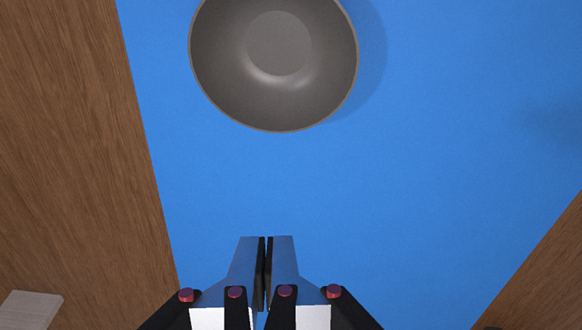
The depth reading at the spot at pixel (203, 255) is 27.8 inches.
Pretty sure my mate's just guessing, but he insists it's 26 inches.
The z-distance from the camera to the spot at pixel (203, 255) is 27.8 inches.
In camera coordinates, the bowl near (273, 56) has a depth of 17 inches.
